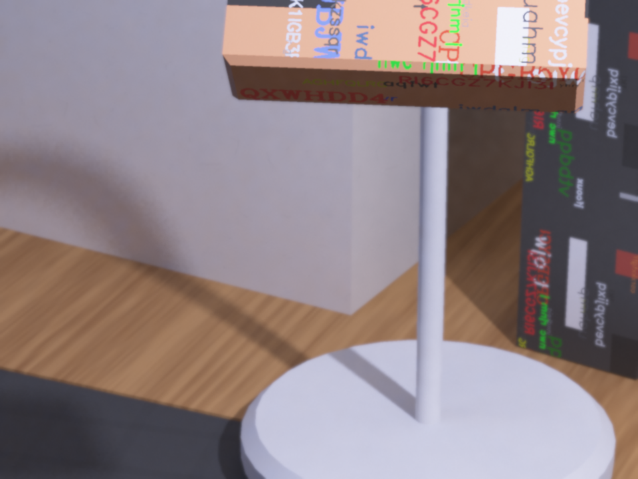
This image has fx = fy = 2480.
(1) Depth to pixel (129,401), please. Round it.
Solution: Maybe 91 cm.
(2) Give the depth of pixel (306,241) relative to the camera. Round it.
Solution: I'd say 97 cm.
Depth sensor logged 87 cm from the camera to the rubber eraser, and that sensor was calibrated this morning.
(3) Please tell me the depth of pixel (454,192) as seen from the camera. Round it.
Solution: About 104 cm.
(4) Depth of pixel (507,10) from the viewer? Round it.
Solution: Its depth is about 62 cm.
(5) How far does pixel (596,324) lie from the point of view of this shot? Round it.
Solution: 93 cm.
